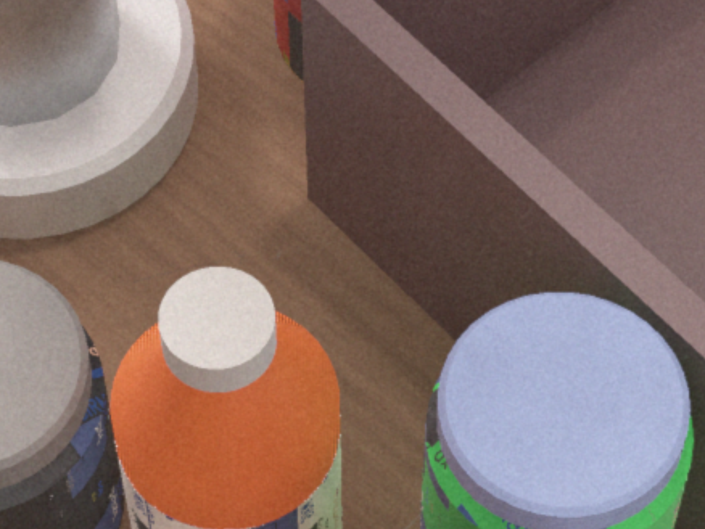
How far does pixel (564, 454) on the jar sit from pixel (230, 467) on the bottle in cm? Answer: about 8.8 centimeters
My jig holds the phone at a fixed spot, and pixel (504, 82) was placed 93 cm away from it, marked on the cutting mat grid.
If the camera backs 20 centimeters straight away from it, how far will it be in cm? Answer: 113 centimeters
